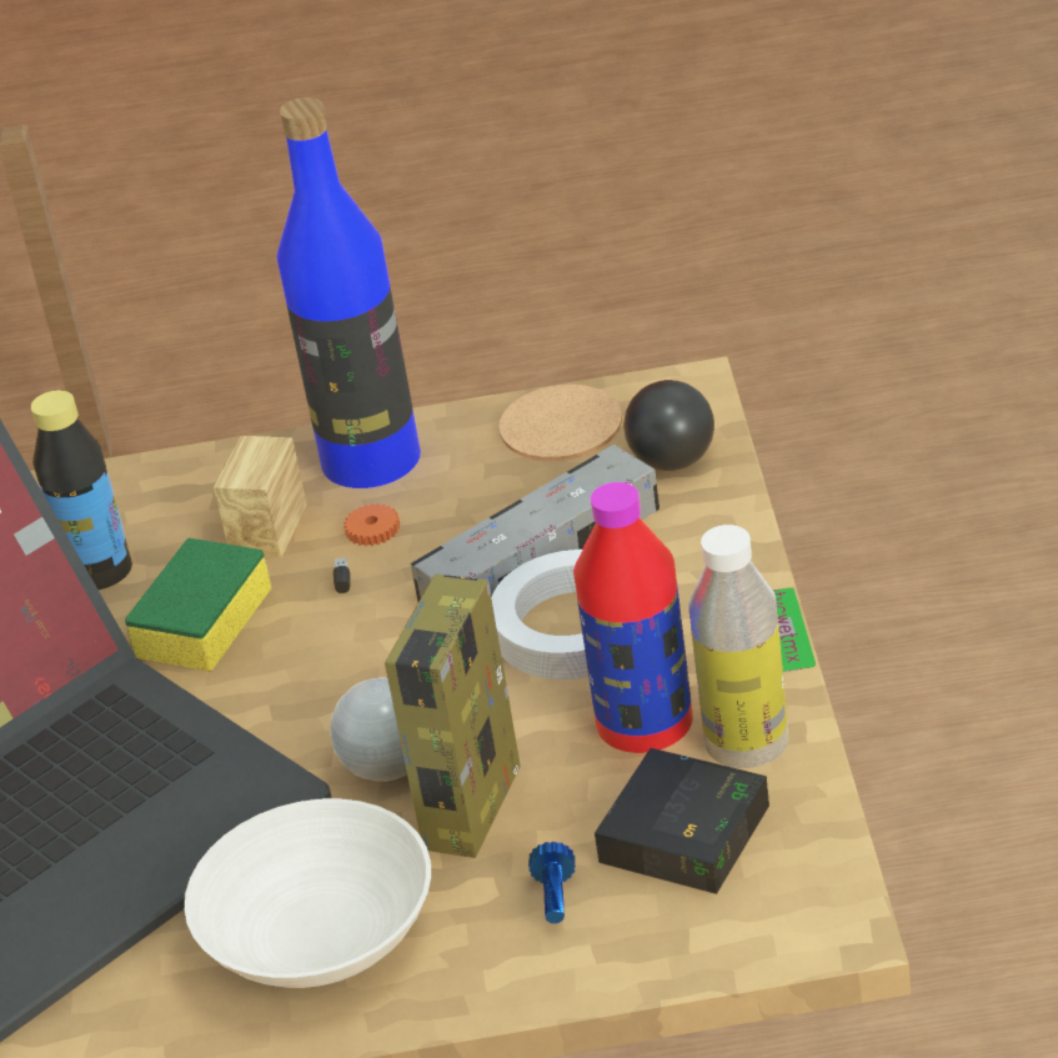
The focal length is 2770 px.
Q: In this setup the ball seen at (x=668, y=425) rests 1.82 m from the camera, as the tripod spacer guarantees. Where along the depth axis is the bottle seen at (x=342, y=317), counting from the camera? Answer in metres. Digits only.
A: 1.8
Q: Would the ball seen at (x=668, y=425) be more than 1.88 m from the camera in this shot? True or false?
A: false
